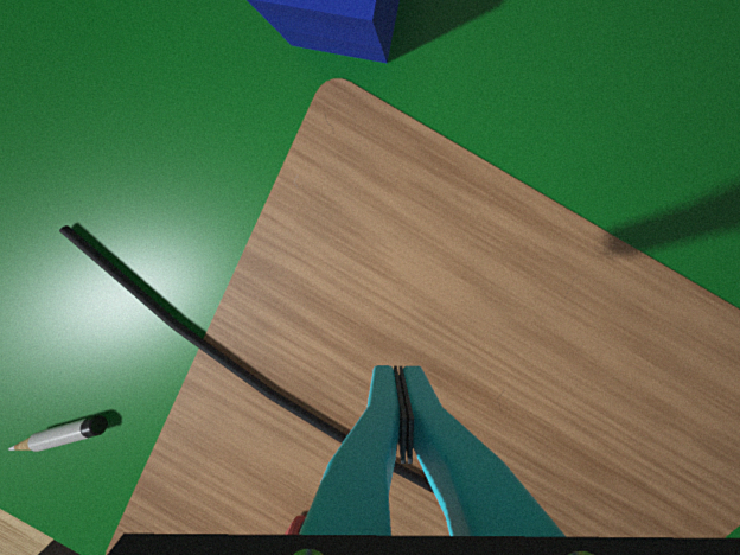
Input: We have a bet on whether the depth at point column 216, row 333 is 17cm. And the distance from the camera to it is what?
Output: Maybe 23.3cm.
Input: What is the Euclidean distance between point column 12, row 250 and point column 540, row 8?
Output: Close to 33.6cm.
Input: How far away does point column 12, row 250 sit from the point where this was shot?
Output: Approximately 24.2cm.
